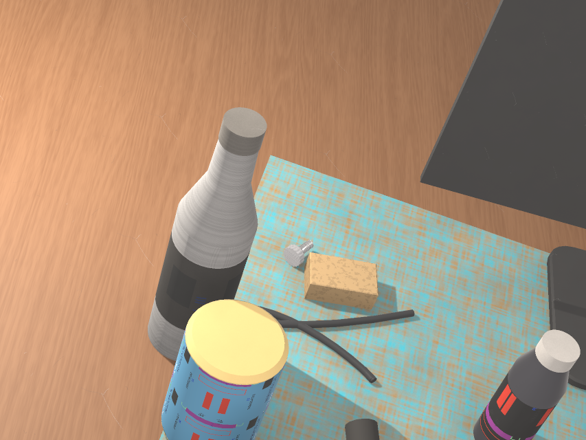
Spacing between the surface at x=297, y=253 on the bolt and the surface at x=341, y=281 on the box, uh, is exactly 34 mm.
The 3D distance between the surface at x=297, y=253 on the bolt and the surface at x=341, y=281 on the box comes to 34 mm.
